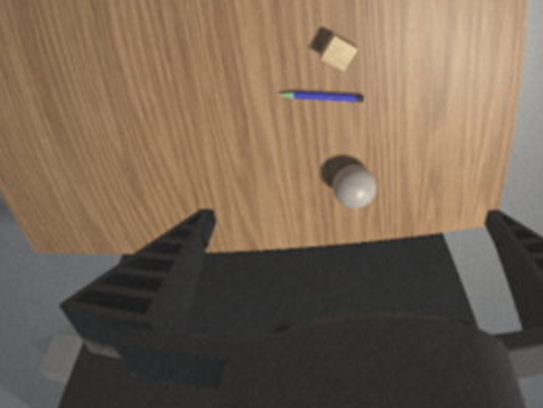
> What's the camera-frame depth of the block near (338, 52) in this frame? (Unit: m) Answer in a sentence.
Along the camera's viewing axis, the block near (338, 52) is 0.379 m out.
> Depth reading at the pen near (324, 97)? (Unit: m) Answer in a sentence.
The camera sees the pen near (324, 97) at a depth of 0.433 m.
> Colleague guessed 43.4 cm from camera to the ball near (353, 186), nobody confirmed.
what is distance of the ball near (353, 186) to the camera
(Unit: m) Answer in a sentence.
The z-distance from the camera to the ball near (353, 186) is 0.457 m.
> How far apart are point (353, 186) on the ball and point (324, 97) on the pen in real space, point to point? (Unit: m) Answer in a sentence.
The 3D distance between point (353, 186) on the ball and point (324, 97) on the pen comes to 0.114 m.
